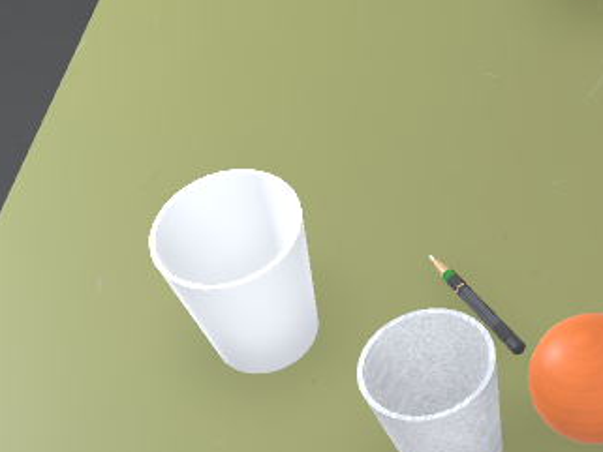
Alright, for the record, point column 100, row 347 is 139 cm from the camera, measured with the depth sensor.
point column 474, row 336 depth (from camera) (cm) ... 124
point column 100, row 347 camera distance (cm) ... 139
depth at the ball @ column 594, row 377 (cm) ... 122
